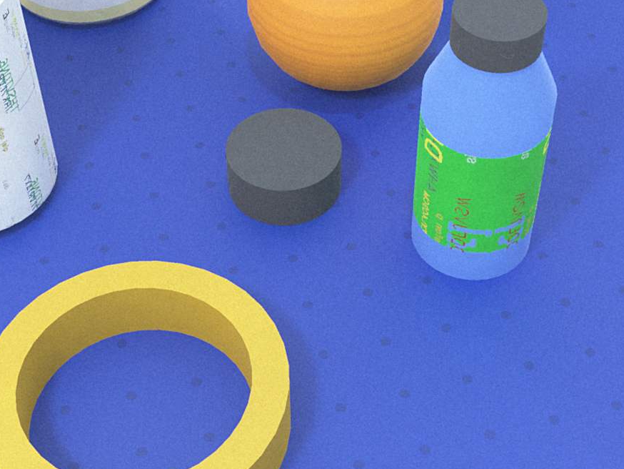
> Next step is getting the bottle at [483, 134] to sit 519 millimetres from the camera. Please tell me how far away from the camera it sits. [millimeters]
396 millimetres
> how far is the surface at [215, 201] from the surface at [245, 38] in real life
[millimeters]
98 millimetres
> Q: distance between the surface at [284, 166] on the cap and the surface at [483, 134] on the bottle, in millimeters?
94 millimetres
